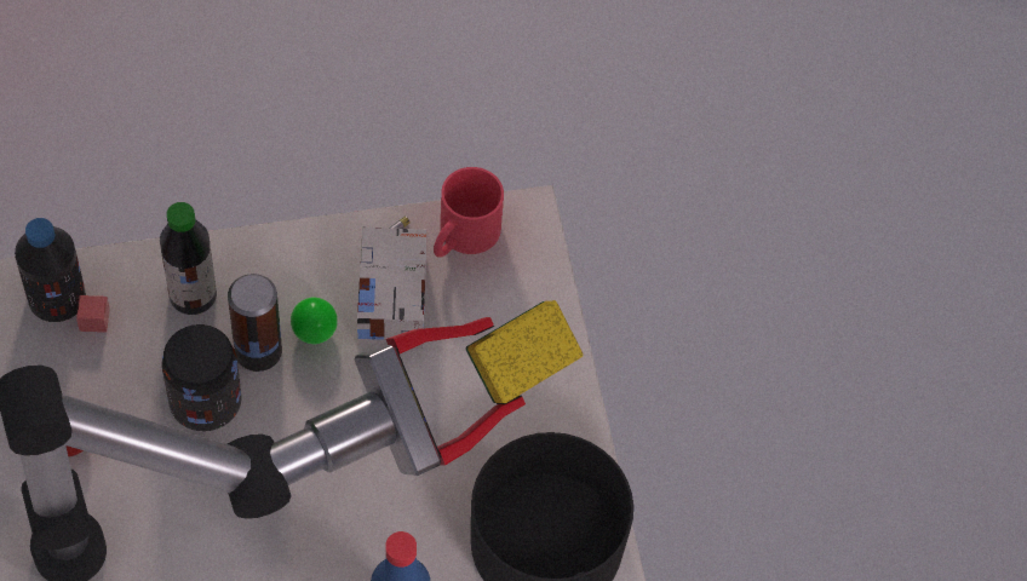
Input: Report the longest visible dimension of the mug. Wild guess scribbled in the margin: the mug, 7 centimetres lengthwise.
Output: 10 centimetres
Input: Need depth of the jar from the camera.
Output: 234 centimetres
